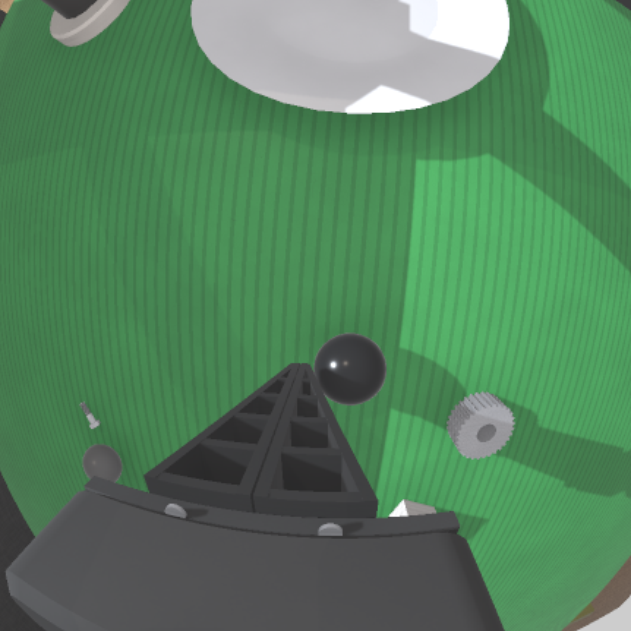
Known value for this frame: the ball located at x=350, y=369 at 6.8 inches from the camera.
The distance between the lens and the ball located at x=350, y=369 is 6.8 inches.
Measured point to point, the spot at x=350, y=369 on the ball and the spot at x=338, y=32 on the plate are 8.7 inches apart.
